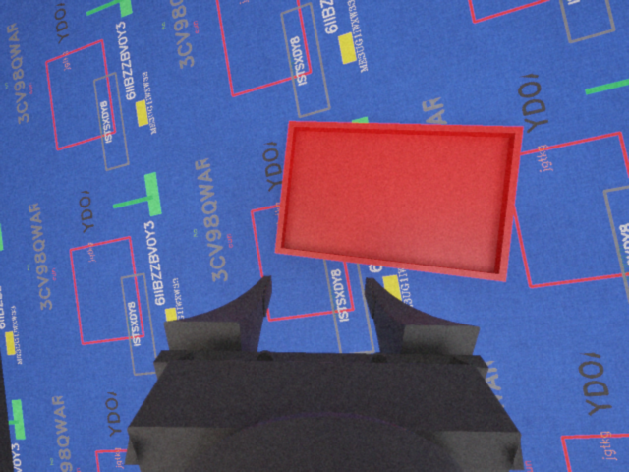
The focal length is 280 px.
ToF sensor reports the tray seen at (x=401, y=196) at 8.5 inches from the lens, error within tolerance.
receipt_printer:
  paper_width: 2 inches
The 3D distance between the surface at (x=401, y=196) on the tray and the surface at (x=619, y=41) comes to 7 inches.
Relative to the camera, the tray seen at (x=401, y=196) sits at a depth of 8.5 inches.
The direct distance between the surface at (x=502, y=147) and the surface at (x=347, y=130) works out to 4.5 inches.
